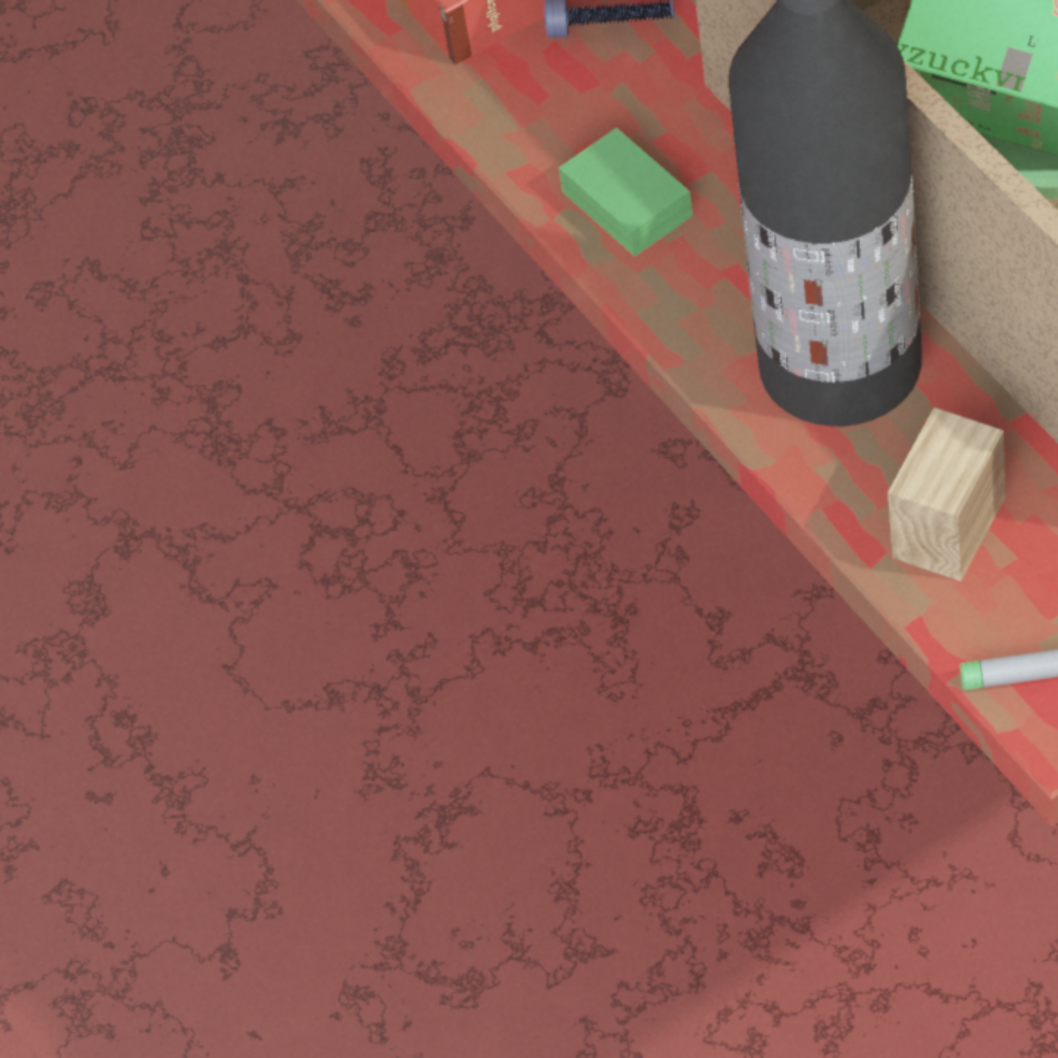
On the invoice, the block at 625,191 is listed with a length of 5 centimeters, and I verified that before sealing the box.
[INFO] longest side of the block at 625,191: 5 centimeters
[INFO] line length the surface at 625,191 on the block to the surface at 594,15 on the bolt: 10 centimeters
